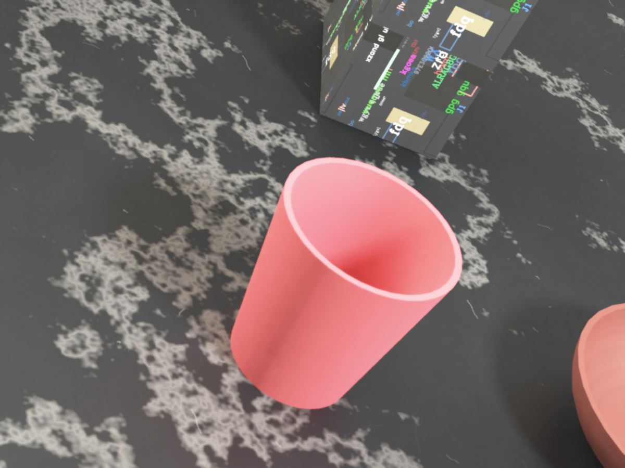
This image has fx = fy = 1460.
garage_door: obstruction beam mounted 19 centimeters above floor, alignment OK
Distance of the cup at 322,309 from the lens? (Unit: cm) Roughly 56 cm from the viewpoint.
